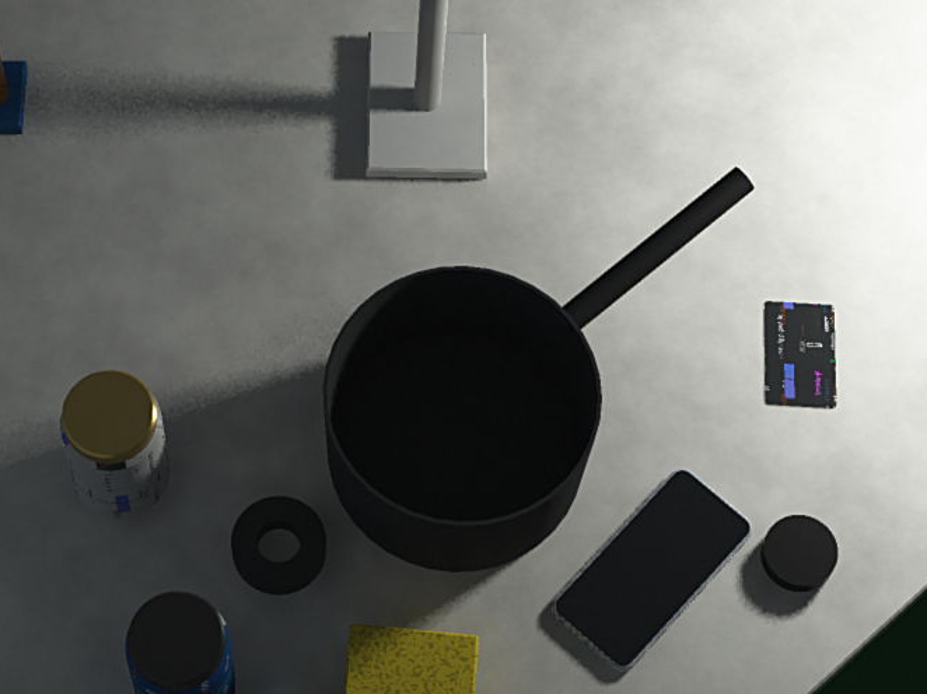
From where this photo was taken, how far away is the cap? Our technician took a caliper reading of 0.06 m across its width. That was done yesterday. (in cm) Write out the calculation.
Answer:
Physical size = 6.0 cm (your figure)
Edge pixels: (766, 536), (833, 570)
Size in the image = sqrt((833 - 766)^2 + (570 - 536)^2) = 75 px
Focal length ≈ 2630 px
Distance from the camera = focal length * physical size / size in the image = 2630 * 6.0 / 75 = 210.4 cm
